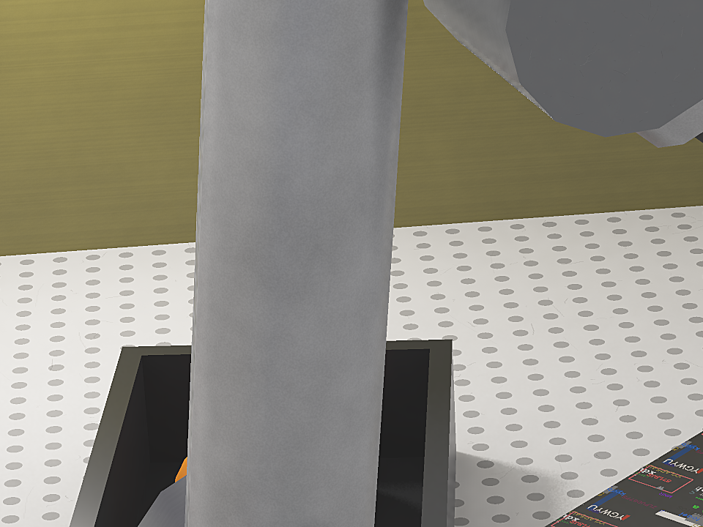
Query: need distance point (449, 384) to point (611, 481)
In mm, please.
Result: 121
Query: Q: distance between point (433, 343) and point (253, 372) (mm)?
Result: 628
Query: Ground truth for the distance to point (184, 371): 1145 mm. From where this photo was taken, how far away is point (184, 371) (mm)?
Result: 1145
